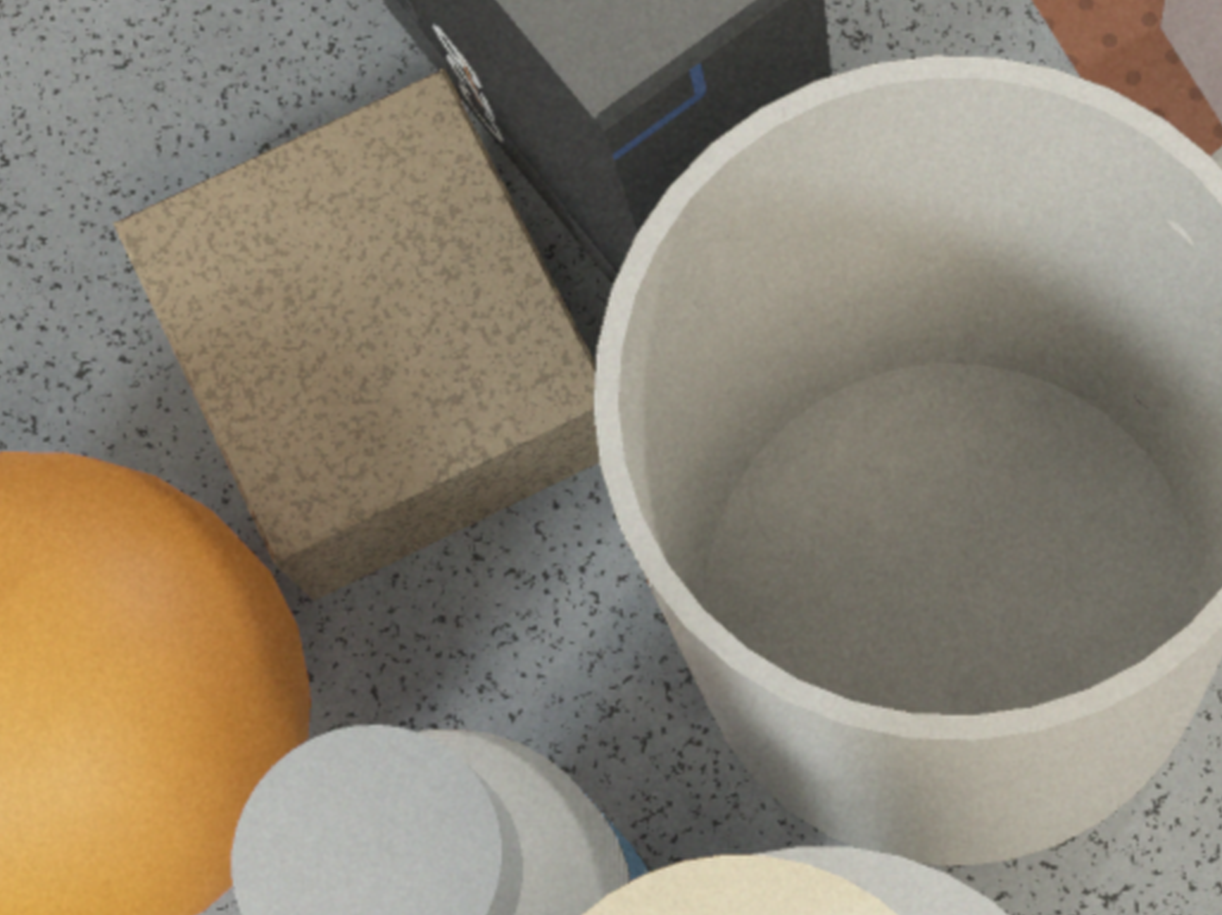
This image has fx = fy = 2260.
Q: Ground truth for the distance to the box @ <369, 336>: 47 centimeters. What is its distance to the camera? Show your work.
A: Depth = 47.0 cm, as given
No estimate is needed, so the answer is 47.0 cm.
